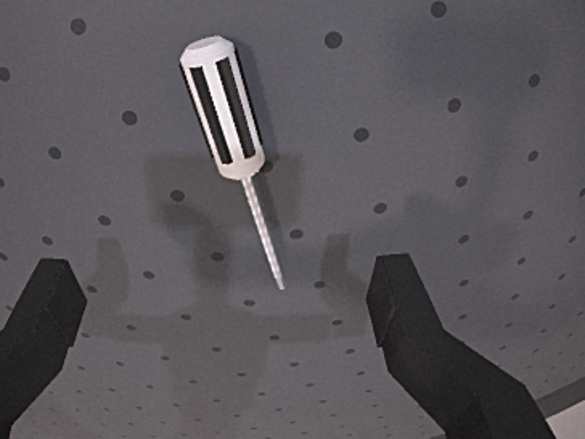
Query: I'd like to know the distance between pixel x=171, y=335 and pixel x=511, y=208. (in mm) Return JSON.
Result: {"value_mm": 219}
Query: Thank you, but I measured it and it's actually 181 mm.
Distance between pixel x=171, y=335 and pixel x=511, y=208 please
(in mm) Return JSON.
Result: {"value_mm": 181}
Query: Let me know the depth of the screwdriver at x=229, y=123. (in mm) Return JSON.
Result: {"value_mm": 105}
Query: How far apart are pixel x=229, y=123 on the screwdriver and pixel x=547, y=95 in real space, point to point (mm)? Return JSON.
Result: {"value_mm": 117}
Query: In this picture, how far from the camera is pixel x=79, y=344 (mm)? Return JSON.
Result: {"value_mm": 207}
